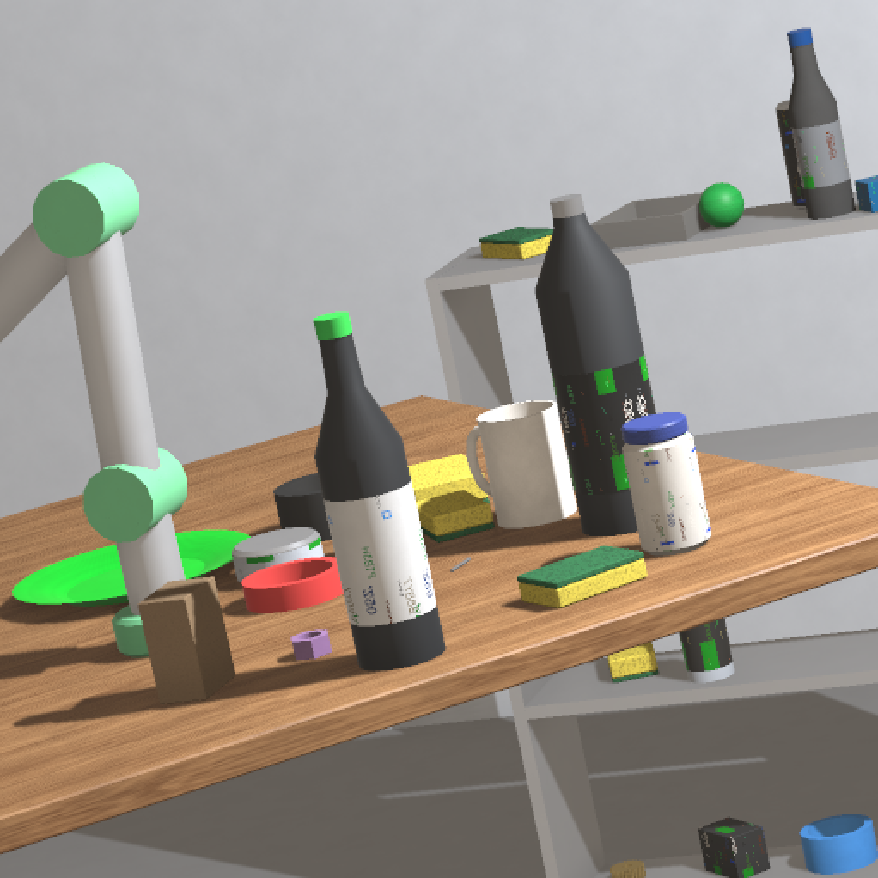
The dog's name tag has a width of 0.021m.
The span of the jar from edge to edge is 0.06m.
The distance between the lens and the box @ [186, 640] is 3.48m.
